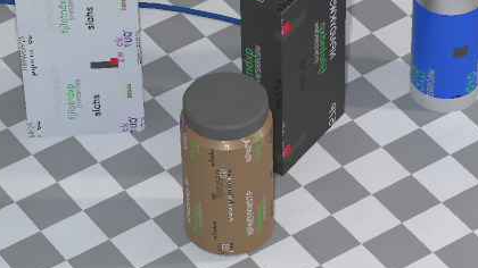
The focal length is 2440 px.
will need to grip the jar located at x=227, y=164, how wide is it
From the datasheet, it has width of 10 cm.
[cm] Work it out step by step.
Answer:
Physical size = 10.0 cm (given)
There's nothing to calculate: the width is 10.0 cm.
